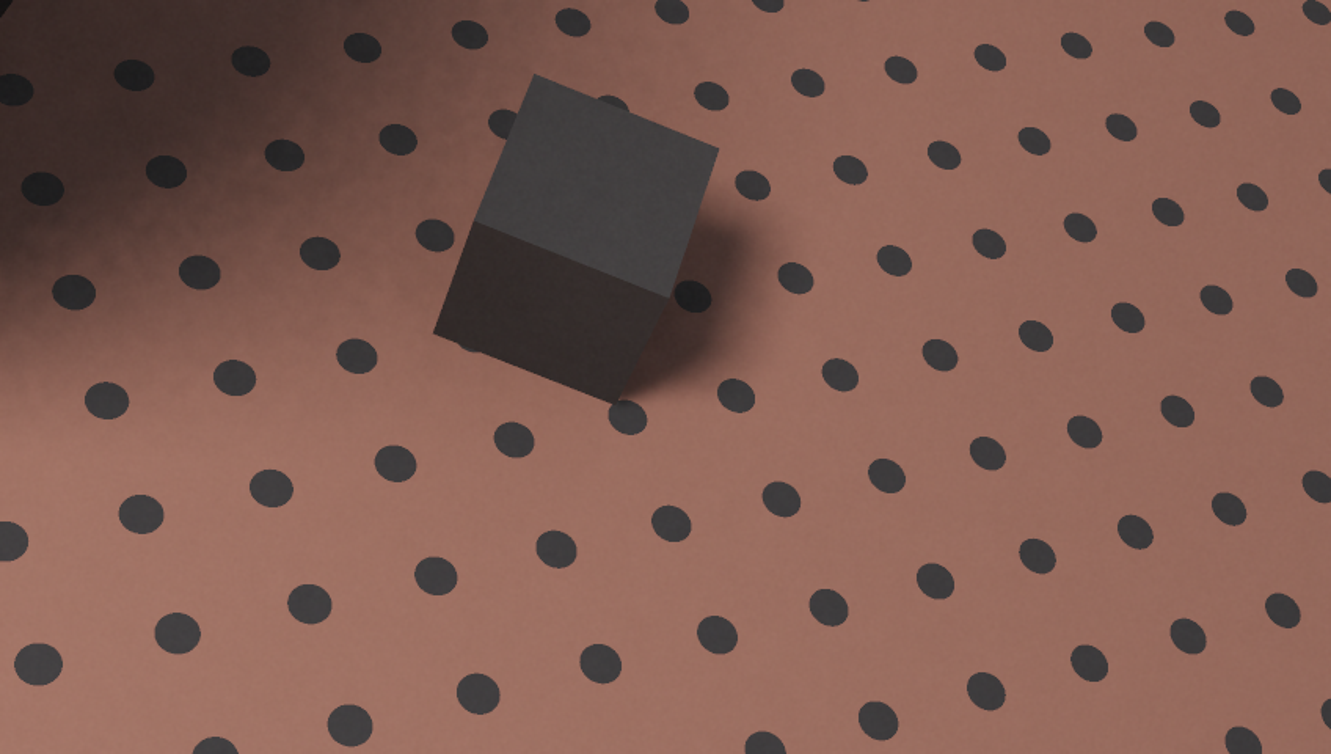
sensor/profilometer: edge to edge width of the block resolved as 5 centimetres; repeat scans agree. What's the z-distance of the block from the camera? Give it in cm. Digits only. 56.2
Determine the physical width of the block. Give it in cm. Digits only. 5
